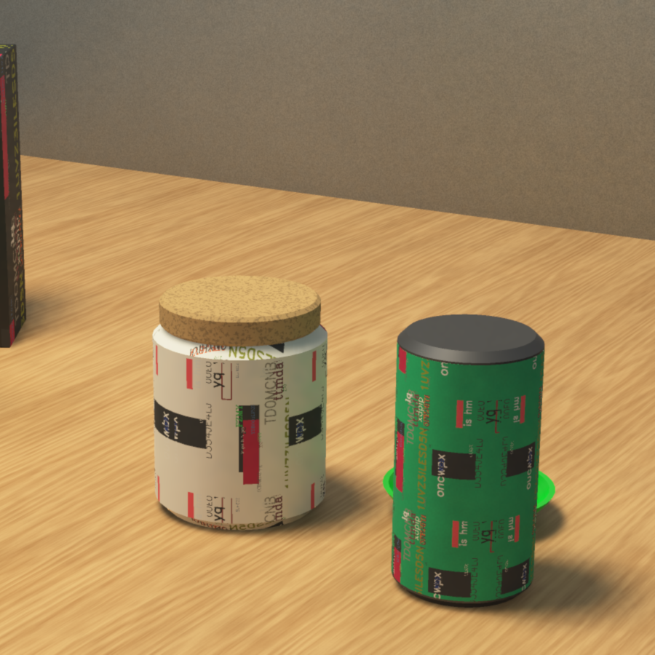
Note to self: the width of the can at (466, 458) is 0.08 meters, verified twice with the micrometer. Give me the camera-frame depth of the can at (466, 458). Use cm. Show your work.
Real size: about 8.0 cm (from the question)
Edges: (394, 458), (538, 463)
Apparent size = sqrt((538 - 394)^2 + (463 - 458)^2) = 144 px
Focal length: about 1800 px
Distance from the camera = focal length * real size / apparent size = 1800 * 8.0 / 144 = 100.0 cm
